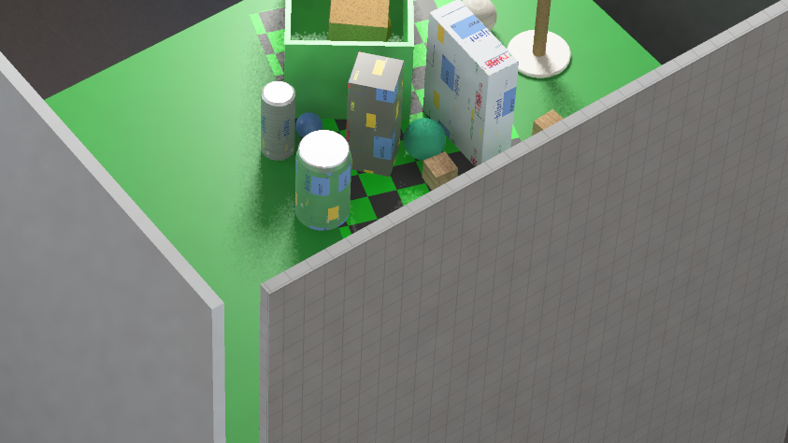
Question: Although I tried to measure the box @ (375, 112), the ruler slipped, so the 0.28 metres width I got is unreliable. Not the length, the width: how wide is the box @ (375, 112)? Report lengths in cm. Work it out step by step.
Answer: Depth ≈ 477.9 cm
Opposite edges: (347, 112), (400, 115)
Span in pixels = √((400 − 347)² + (115 − 112)²) = 53 px
Focal length ≈ 3120 px
True span = depth × span in pixels / focal length = 477.9 × 53 / 3120 = 8.1 cm
